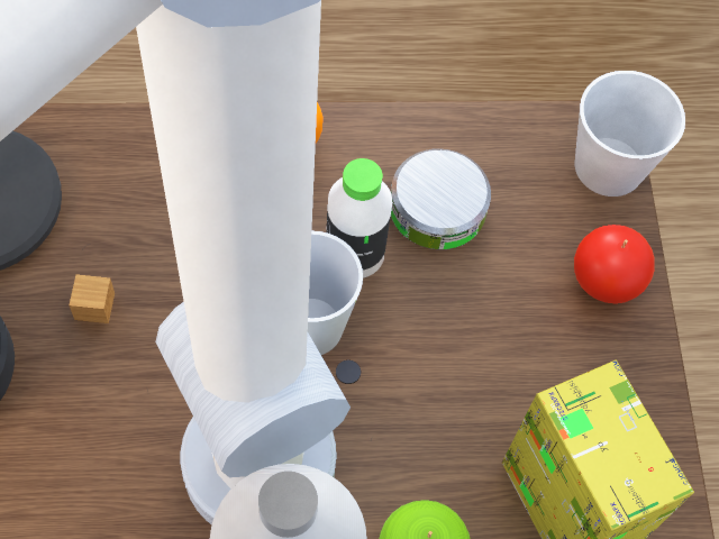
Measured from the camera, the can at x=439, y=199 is 100.2 cm away.
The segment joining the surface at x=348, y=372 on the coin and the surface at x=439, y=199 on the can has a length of 16.6 cm.
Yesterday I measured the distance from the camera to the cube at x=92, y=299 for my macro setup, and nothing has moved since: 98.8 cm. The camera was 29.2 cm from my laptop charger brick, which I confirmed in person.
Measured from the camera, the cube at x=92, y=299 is 98.8 cm away.
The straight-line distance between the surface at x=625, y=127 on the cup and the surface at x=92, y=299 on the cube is 50.7 cm.
